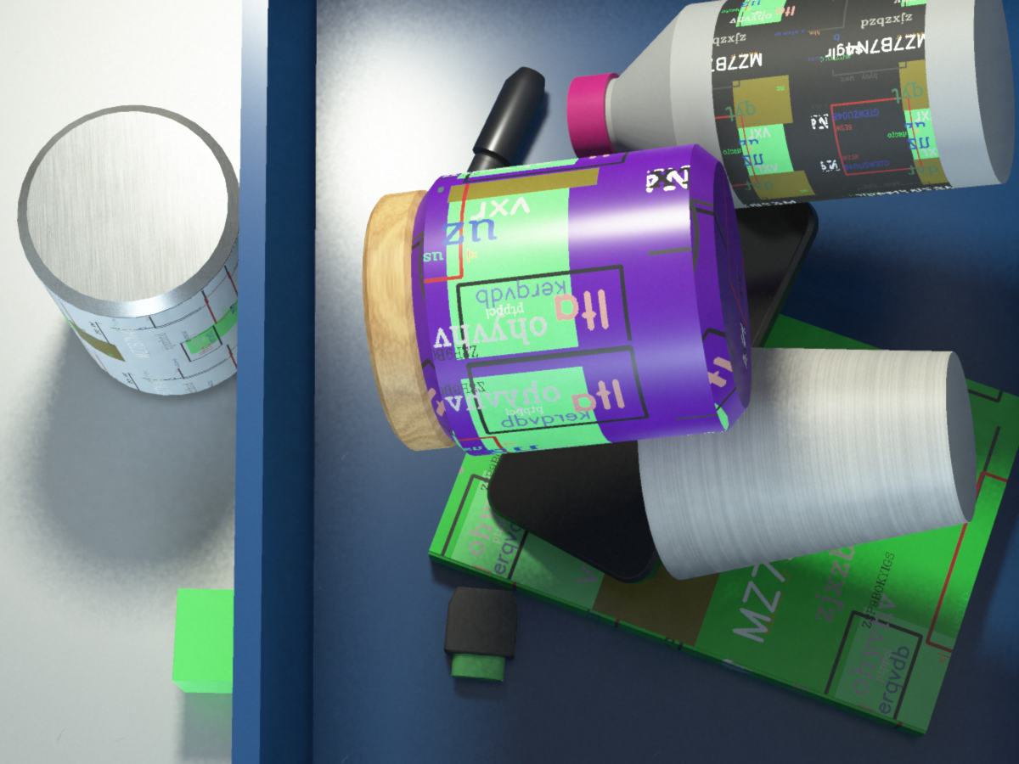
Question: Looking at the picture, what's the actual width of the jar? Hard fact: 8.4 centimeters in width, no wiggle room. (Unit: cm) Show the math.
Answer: True span = 8.4 cm (given)
Answer: 8.4 cm
